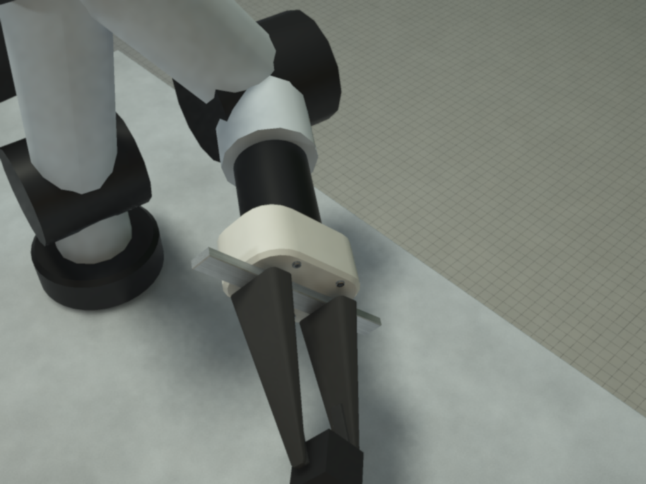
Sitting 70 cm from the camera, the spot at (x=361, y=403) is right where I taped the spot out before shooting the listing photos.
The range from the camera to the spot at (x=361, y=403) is 70 cm.
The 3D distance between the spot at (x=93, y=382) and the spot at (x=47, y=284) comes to 11.1 cm.
